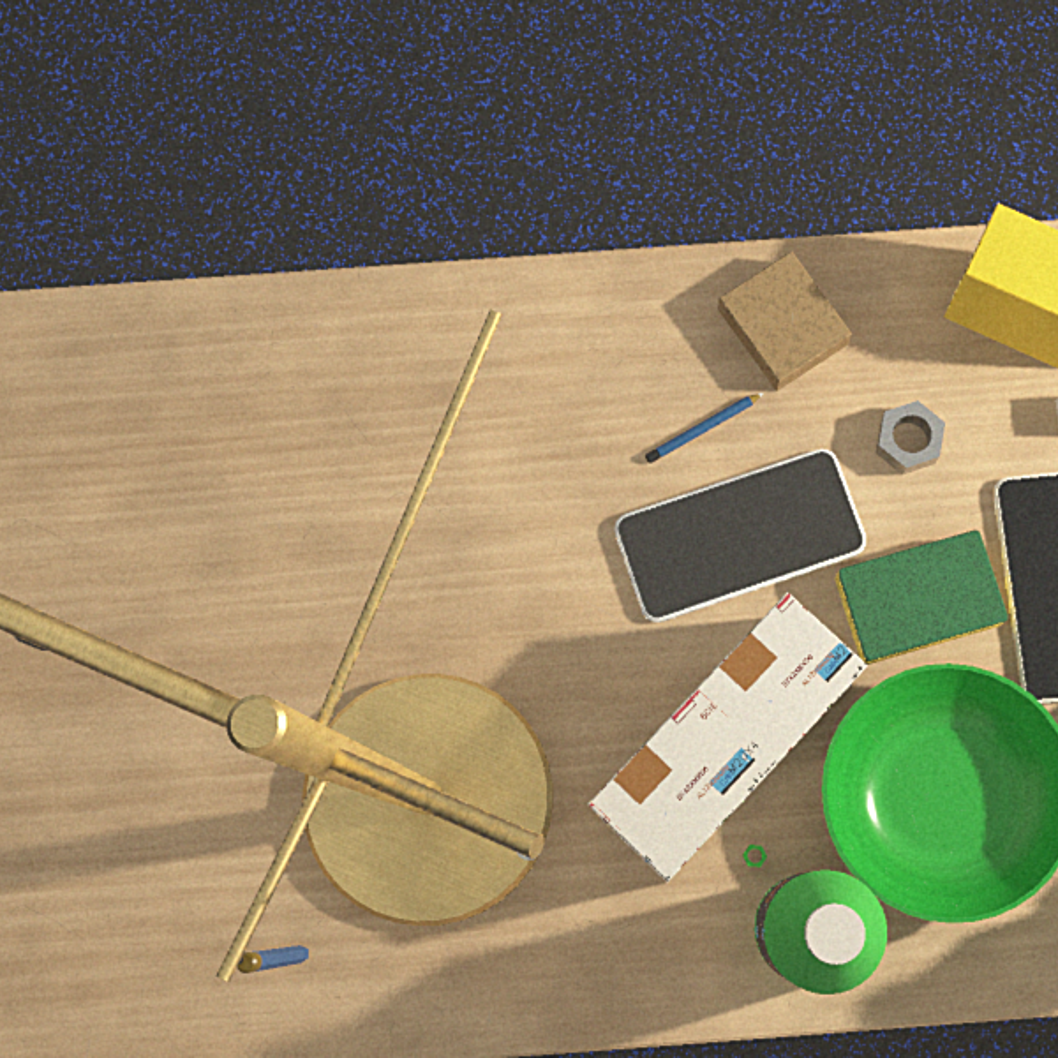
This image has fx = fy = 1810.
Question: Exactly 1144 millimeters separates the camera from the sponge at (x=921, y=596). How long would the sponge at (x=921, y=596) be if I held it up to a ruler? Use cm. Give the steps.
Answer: Depth ≈ 114.4 cm (your figure)
Edges: (848, 618), (994, 575)
Size in pixels = √((994 - 848)² + (618 - 575)²) = 152 px
Real size = depth · size in pixels / focal length = 114.4 · 152 / 1810 = 9.6 cm
